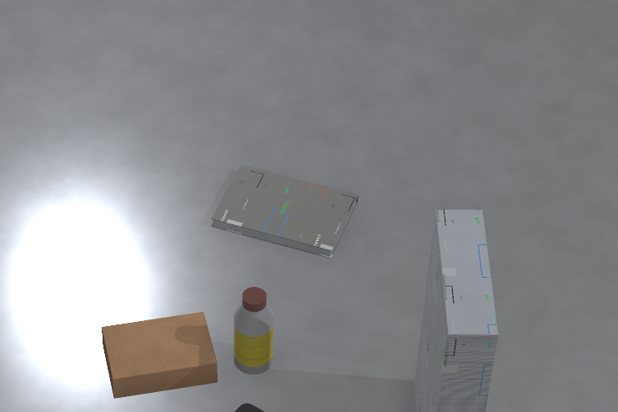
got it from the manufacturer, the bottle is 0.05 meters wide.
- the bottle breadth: 0.05 meters
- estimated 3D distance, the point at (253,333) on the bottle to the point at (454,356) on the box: 0.36 meters
